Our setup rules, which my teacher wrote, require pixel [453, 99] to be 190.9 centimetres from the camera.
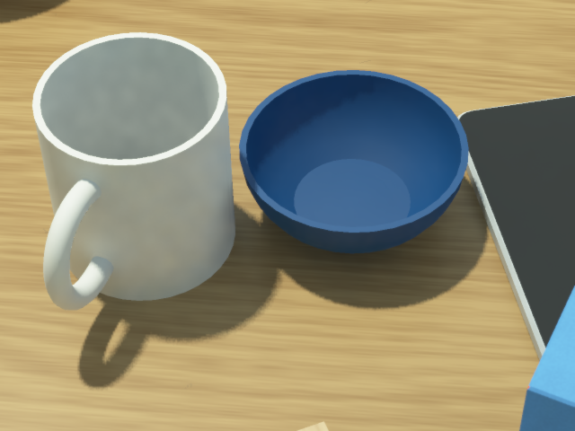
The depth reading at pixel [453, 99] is 68.6 centimetres.
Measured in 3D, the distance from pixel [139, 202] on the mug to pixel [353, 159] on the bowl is 13 centimetres.
